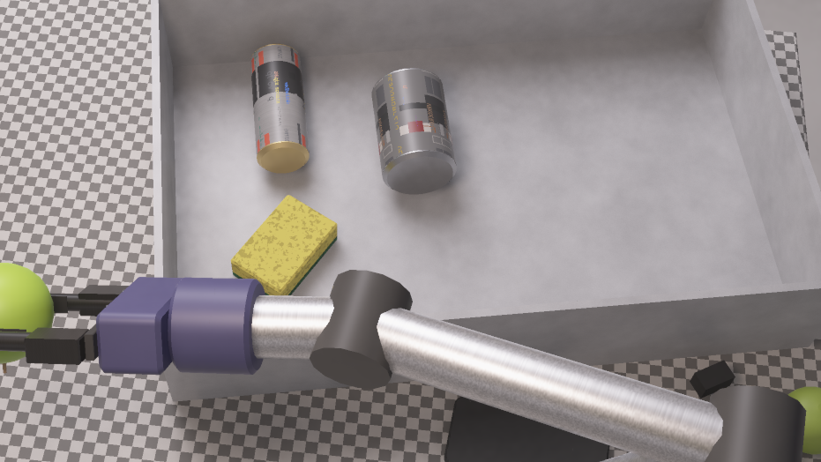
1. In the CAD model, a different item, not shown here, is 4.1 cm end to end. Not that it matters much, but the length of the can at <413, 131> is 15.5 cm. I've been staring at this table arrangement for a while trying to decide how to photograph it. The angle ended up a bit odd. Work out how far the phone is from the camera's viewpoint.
133.6 cm
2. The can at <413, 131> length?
15.5 cm
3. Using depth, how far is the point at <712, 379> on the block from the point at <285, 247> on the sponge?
50.8 cm
